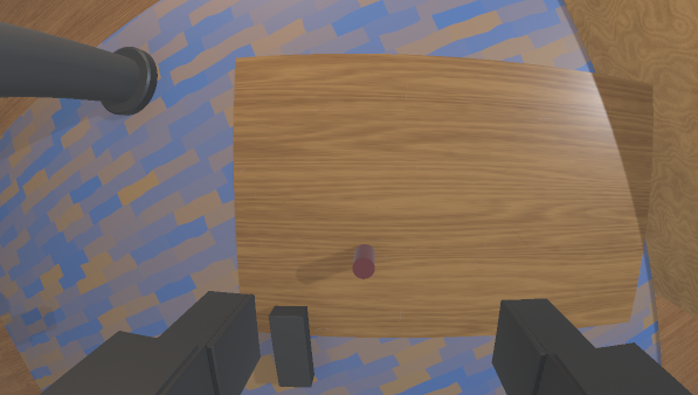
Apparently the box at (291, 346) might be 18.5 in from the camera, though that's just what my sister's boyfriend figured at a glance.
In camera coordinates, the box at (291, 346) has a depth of 17.3 in.
